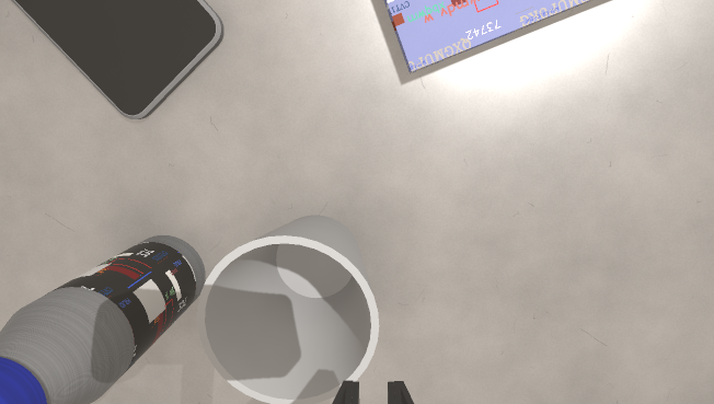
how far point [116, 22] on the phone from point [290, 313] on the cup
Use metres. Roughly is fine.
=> About 0.17 m.
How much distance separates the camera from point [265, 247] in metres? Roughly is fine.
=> Maybe 0.24 m.
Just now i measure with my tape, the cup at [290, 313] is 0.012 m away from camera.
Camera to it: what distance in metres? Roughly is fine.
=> 0.012 m can't be right. It looks like about 0.25 m.
